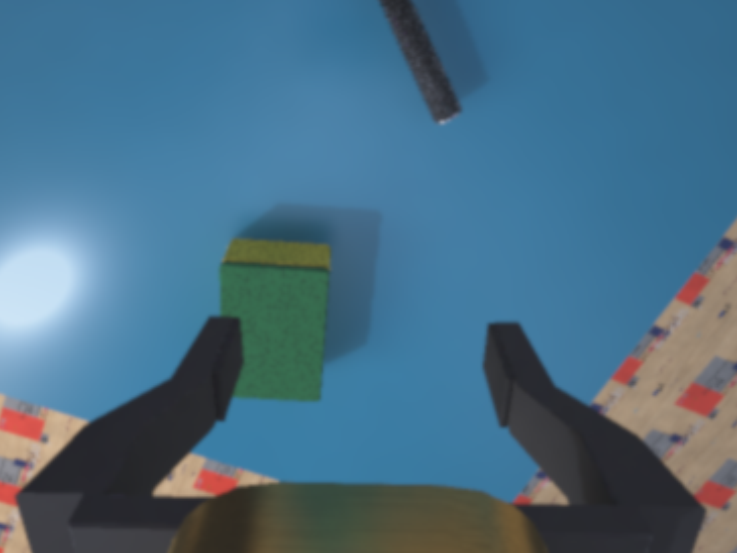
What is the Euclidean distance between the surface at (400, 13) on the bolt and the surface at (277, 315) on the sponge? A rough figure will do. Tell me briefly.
Just about 8 in.
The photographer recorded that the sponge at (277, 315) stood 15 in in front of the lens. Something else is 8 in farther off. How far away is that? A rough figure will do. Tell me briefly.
That would be 23 in.
